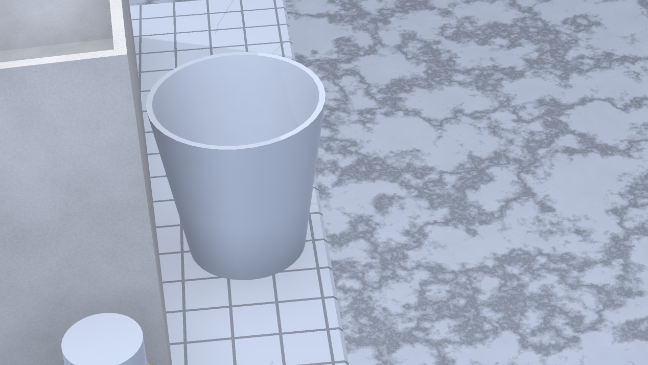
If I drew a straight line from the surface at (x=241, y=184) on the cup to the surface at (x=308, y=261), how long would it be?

~8 cm.

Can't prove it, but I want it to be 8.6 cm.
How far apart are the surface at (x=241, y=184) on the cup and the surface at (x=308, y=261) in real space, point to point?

~8 cm.

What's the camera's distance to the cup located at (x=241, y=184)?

~63.8 cm.

